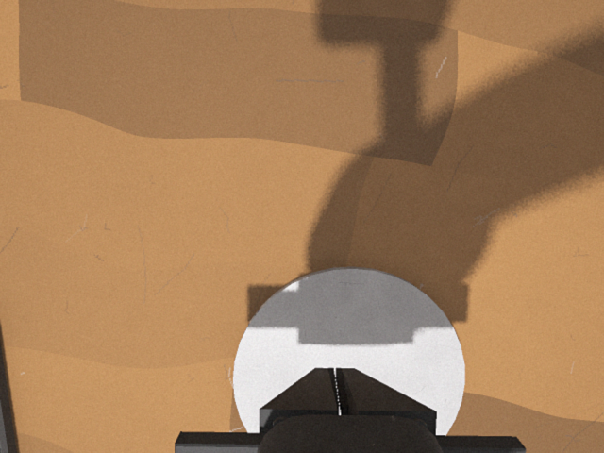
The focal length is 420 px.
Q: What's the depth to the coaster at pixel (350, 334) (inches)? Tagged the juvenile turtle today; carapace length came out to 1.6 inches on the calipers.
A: approximately 7.1 inches
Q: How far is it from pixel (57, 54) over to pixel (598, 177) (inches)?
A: approximately 9 inches
